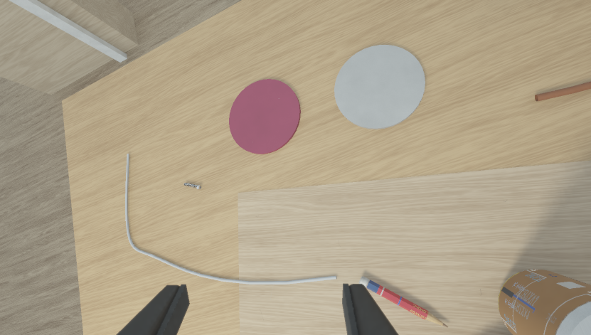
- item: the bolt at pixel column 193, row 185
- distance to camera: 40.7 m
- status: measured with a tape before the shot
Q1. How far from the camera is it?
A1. Roughly 40.7 centimeters. The 40.7 m figure must have the wrong number or unit.

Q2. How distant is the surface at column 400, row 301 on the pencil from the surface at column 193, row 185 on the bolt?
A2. About 27.5 centimeters

